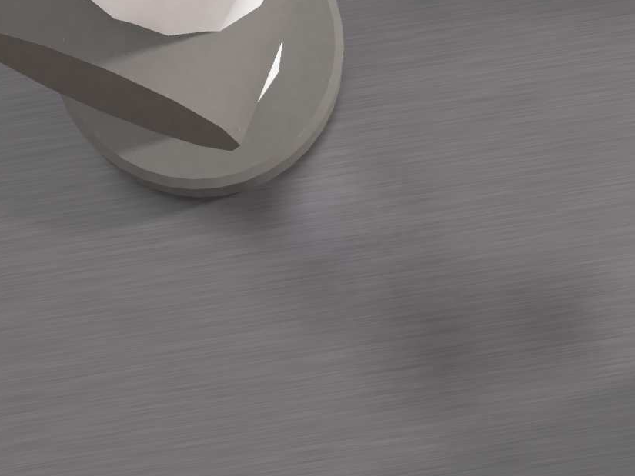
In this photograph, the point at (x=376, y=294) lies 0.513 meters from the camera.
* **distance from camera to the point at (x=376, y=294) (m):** 0.513
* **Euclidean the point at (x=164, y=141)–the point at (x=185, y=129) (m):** 0.101
